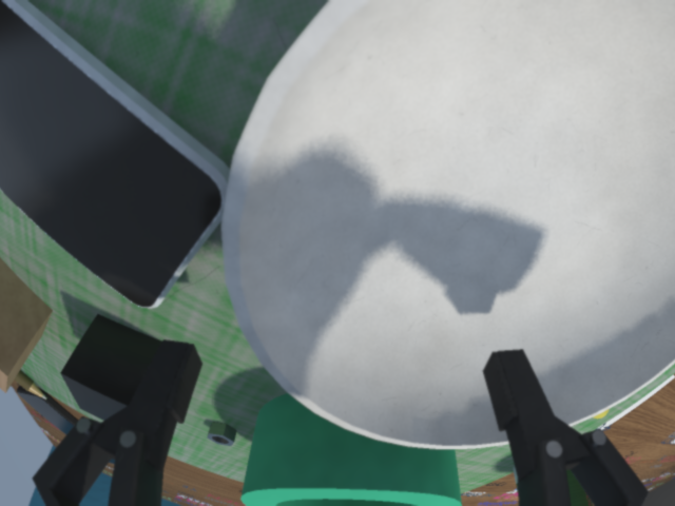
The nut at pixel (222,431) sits 0.18m from the camera.
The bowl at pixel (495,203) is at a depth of 0.09m.
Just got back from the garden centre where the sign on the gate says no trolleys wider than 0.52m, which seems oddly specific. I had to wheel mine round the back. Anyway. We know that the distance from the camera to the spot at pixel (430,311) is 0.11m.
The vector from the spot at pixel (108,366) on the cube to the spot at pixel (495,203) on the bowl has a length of 0.16m.
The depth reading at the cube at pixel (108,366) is 0.12m.
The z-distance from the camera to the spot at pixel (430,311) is 0.11m.
